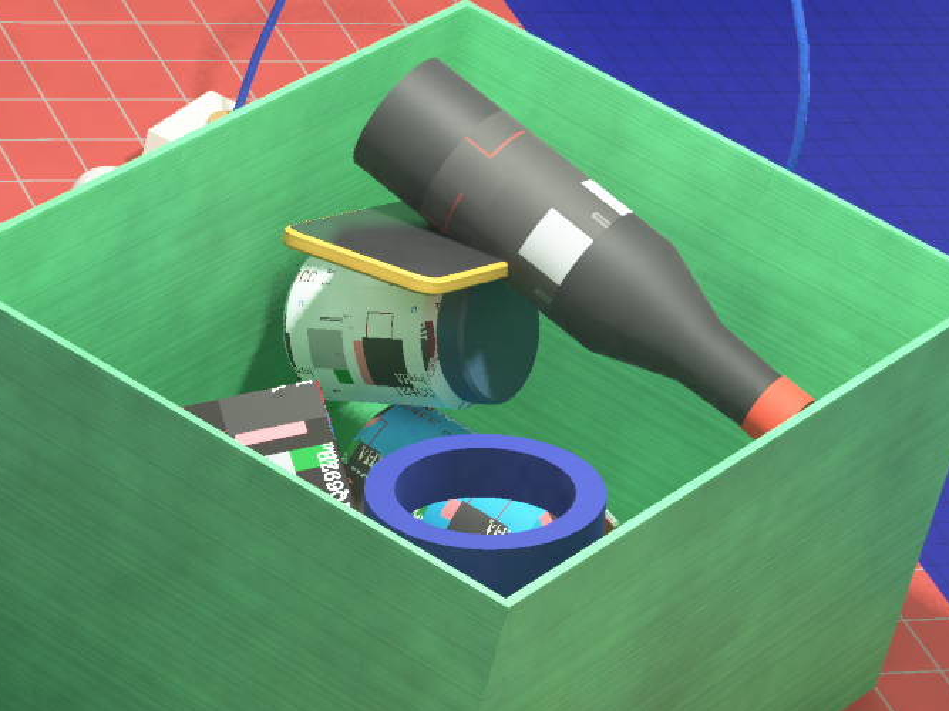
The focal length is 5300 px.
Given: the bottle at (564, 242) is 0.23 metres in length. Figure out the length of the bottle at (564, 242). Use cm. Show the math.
Physical size ≈ 23.0 cm (given)
No estimate is needed, so the answer is 23.0 cm.
